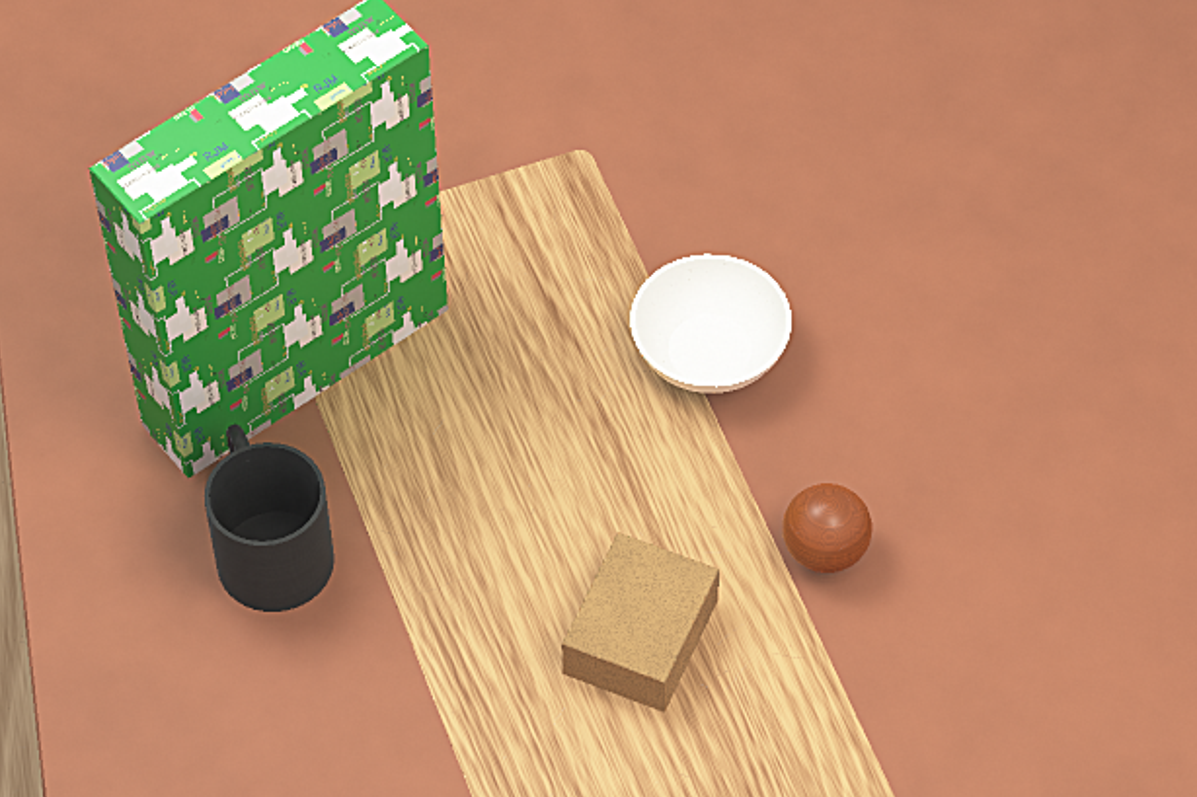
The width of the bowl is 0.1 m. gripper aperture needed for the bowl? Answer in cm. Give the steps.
Real size ≈ 10.0 cm (given)
No estimate is needed, so the answer is 10.0 cm.
